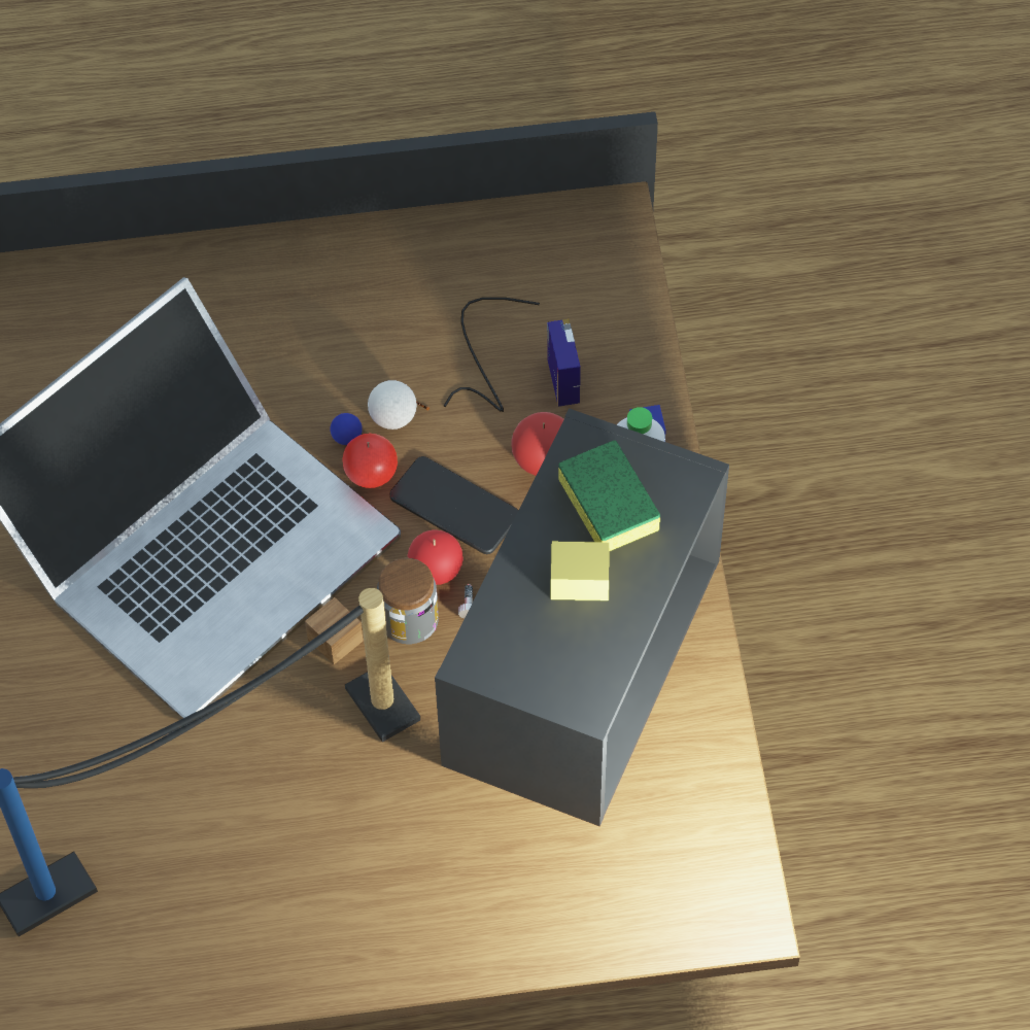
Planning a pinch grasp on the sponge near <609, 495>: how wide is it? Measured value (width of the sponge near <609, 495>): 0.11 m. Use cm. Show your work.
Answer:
Actual size = 11.0 cm (as stated)
Answer: 11.0 cm
